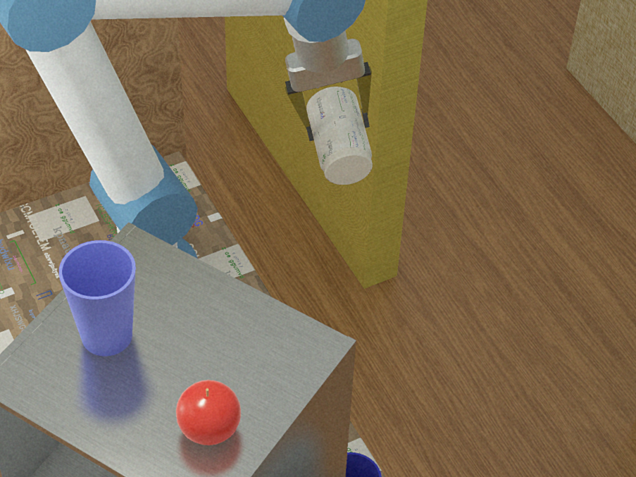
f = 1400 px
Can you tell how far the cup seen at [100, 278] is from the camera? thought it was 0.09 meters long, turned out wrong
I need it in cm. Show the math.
Actual span ≈ 11.8 cm
Edge pixels: (97, 240), (97, 354)
Apparent span = 354 − 240 = 114 px
Distance = focal length × actual span ÷ apparent span = 1400 × 11.8 ÷ 114 = 144.9 cm
